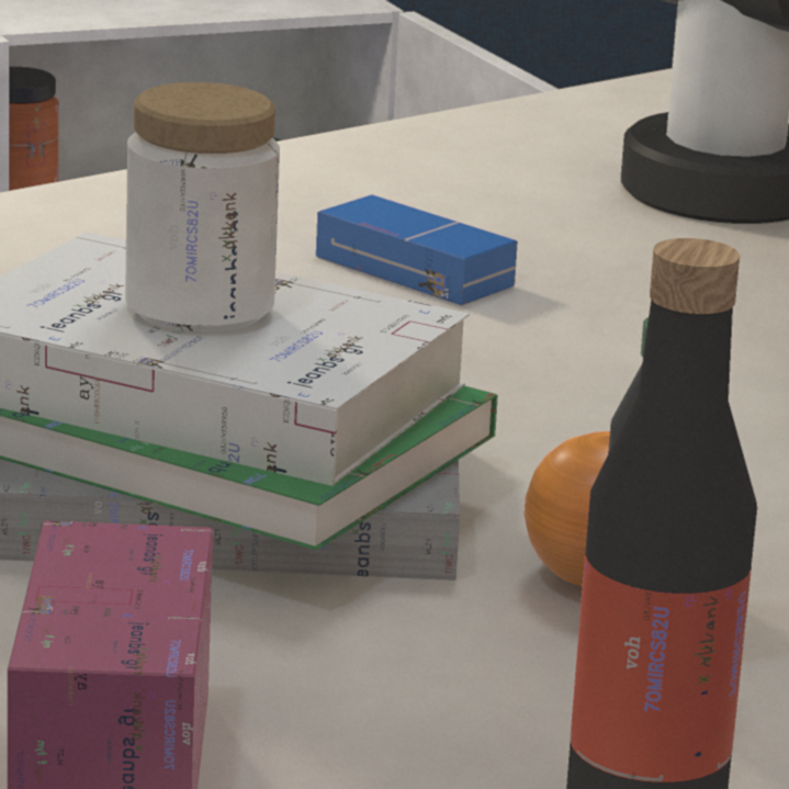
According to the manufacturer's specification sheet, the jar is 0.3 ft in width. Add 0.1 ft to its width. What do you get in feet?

0.4 ft.

